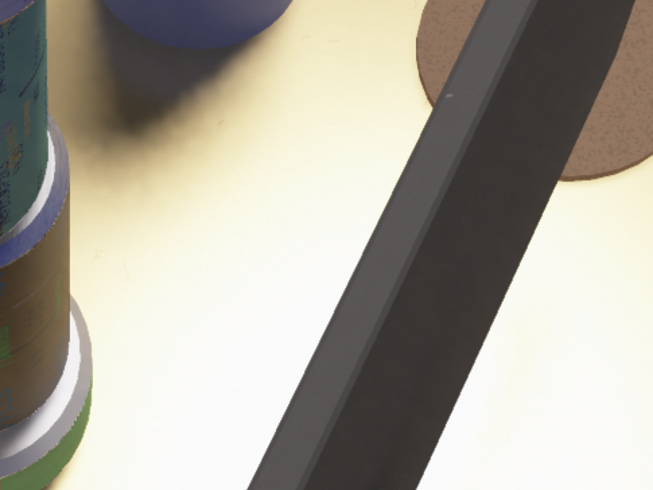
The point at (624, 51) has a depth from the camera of 962 millimetres.
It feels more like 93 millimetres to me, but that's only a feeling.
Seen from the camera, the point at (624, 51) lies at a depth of 962 millimetres.
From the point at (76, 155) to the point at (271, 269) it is 78 millimetres.
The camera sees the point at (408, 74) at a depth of 955 millimetres.
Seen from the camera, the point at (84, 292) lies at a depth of 908 millimetres.
